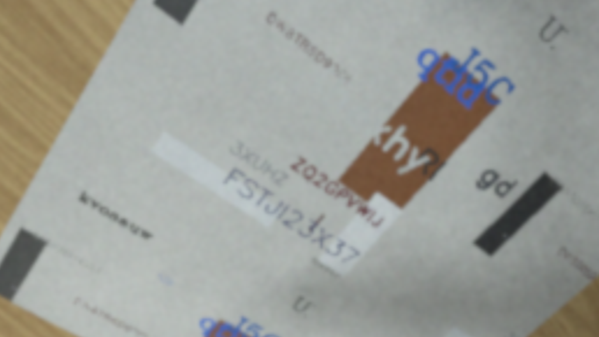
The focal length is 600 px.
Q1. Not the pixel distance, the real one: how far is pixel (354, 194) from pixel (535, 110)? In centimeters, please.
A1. 7.6 centimeters.

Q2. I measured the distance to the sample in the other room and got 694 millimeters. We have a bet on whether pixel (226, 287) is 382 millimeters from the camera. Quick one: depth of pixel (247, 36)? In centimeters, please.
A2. 22.1 centimeters.

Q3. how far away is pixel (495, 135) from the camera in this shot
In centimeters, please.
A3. 22.6 centimeters.

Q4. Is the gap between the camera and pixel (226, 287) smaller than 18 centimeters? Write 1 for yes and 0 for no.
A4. 0

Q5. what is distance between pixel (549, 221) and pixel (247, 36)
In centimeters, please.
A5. 13.9 centimeters.

